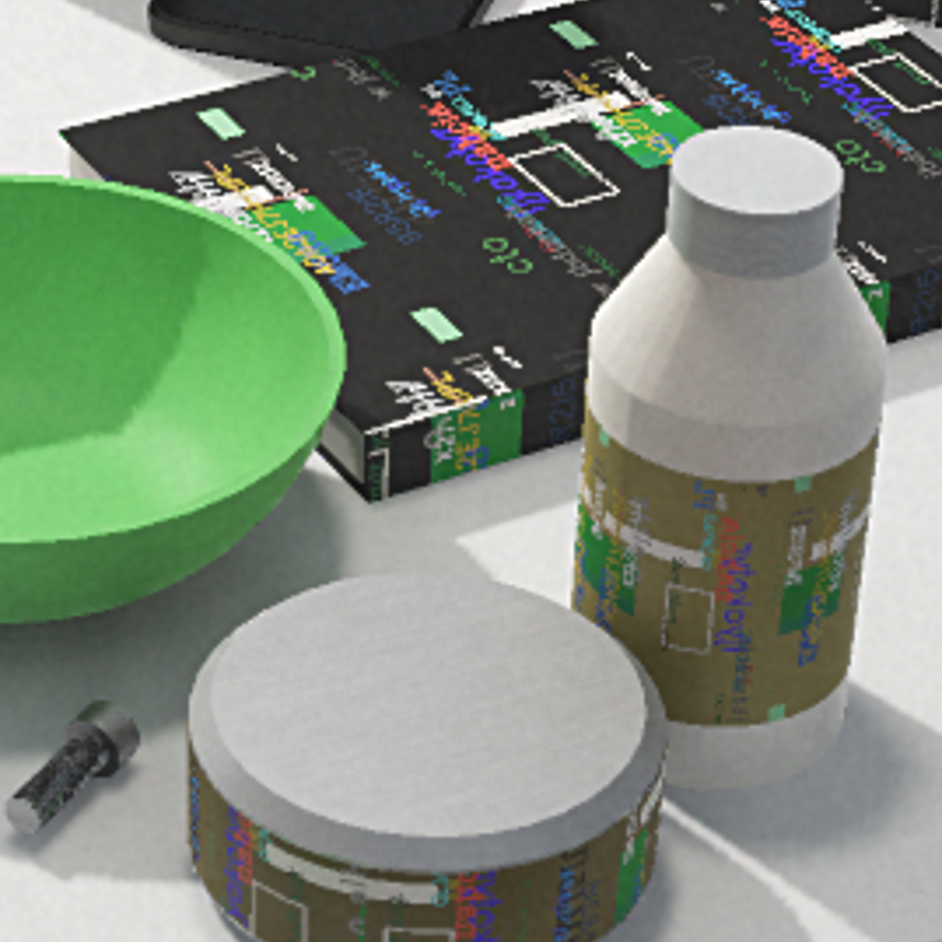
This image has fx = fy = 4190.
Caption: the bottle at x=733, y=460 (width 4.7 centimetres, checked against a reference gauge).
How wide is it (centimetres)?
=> 4.7 cm
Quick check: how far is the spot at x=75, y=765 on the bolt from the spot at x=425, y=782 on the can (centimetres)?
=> 6.8 cm
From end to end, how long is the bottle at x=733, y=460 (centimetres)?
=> 11 cm
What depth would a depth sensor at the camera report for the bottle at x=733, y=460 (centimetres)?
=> 65.4 cm
